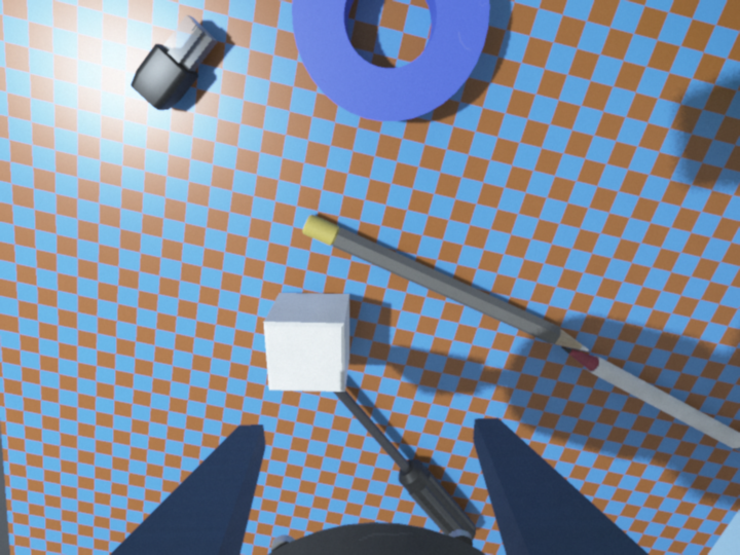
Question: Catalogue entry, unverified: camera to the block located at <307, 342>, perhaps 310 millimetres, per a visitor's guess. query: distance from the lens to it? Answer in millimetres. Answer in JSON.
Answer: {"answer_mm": 188}

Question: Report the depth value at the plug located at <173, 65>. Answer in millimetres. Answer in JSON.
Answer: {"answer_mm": 169}

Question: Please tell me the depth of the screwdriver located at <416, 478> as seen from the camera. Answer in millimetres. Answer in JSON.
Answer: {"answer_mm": 235}

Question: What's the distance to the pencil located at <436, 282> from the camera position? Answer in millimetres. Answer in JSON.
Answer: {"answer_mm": 203}

